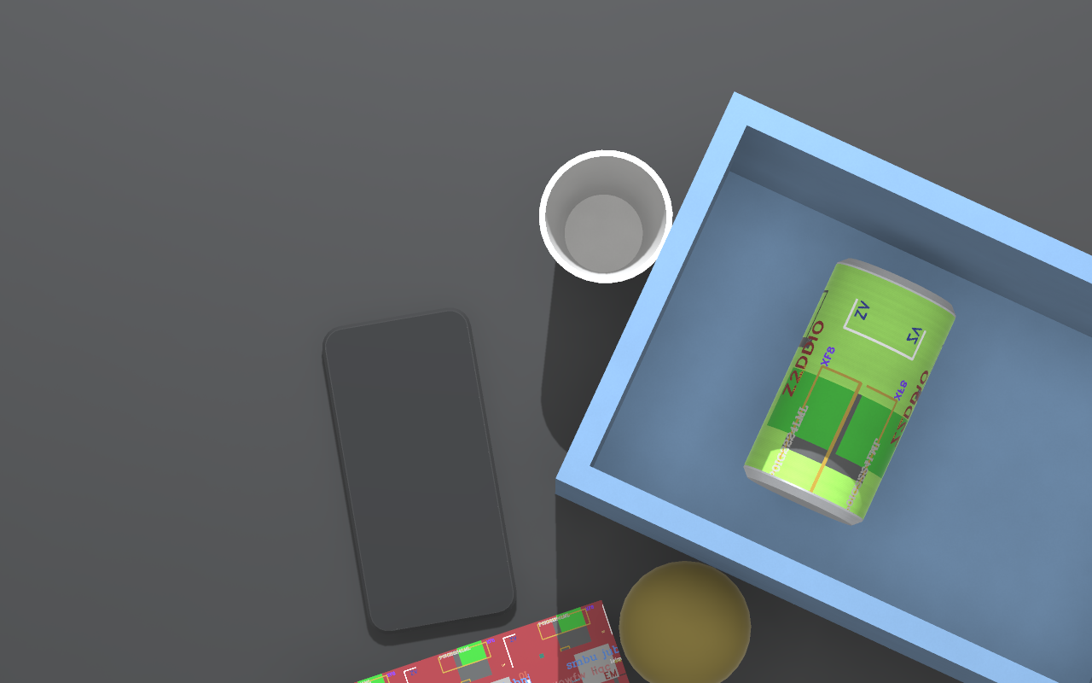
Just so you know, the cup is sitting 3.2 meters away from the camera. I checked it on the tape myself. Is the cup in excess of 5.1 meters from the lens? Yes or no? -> No
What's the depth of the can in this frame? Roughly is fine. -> About 3.1 meters
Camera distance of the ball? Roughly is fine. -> About 3.1 meters
